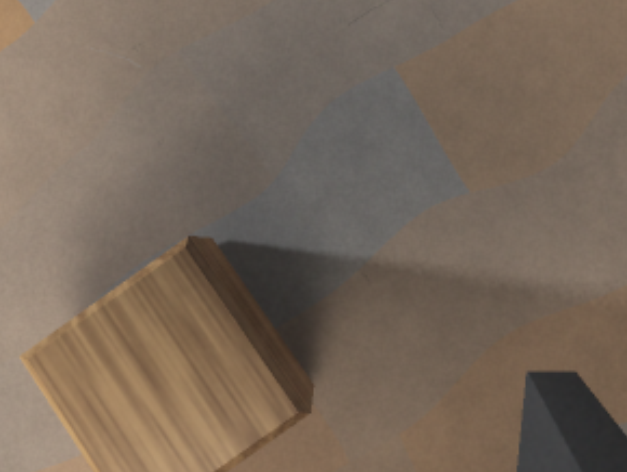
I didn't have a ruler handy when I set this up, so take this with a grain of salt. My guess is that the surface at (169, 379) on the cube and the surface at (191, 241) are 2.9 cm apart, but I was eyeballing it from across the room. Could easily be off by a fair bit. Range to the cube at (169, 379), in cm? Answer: 16.1 cm
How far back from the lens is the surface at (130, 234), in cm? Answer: 19.7 cm
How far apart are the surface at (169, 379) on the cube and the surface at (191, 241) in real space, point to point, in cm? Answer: 2.3 cm
